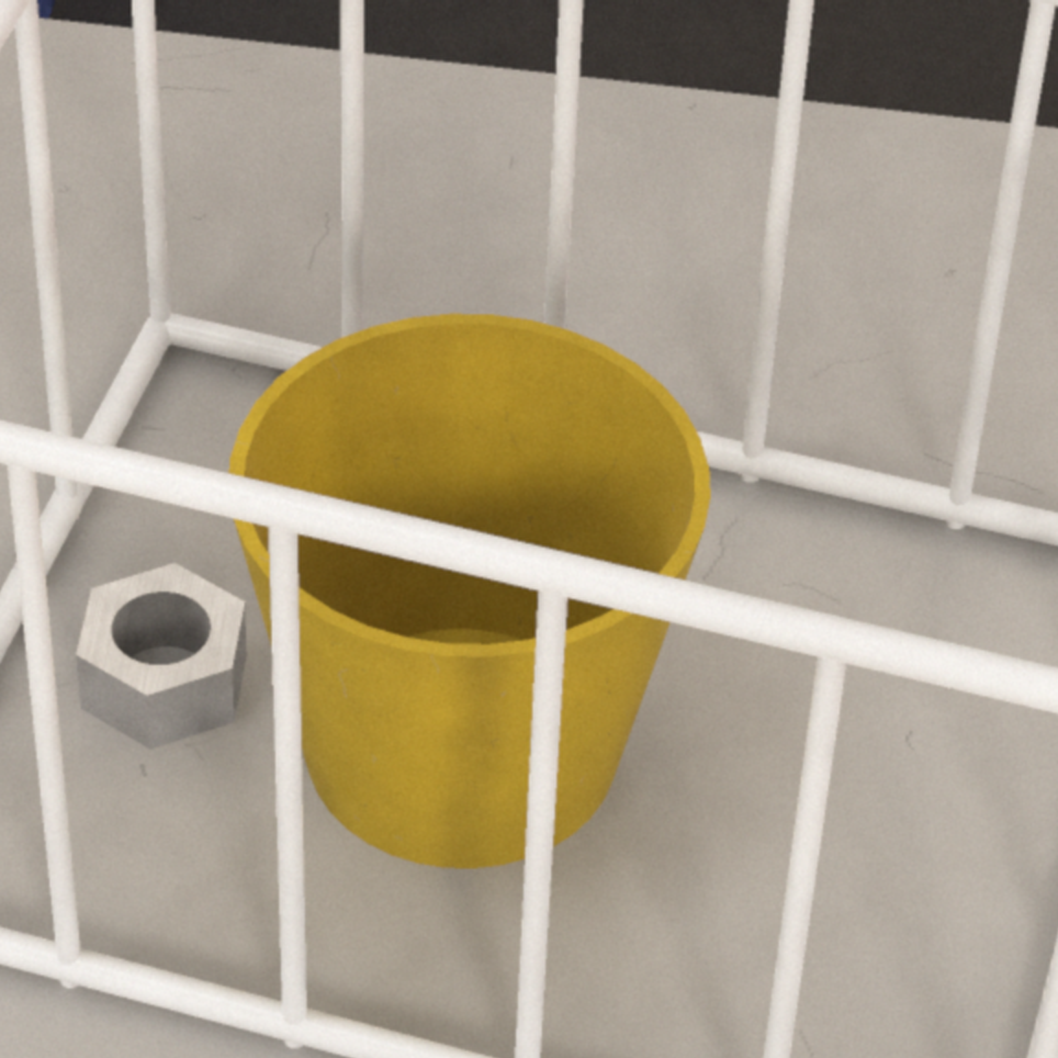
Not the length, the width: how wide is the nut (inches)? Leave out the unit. 1.3
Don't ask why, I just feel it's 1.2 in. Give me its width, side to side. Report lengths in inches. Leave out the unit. 1.3
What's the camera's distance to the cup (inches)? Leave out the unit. 29.2
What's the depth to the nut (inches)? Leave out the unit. 30.1
